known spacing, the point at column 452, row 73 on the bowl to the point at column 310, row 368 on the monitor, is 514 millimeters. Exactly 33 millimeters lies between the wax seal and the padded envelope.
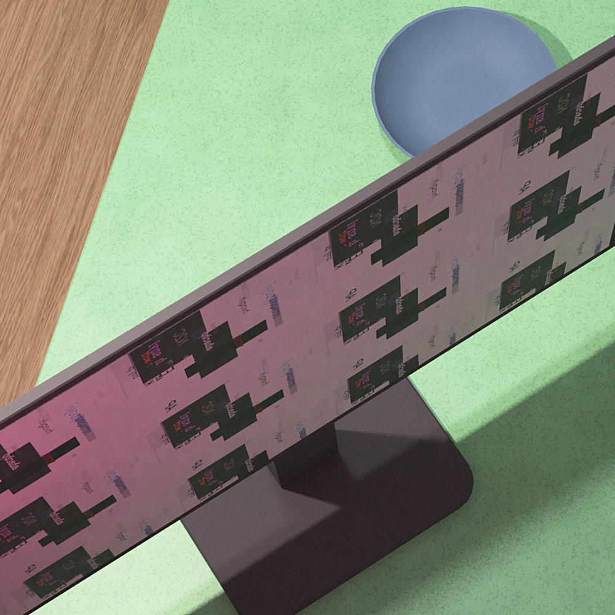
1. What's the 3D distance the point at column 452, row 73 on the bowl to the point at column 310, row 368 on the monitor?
514 millimeters
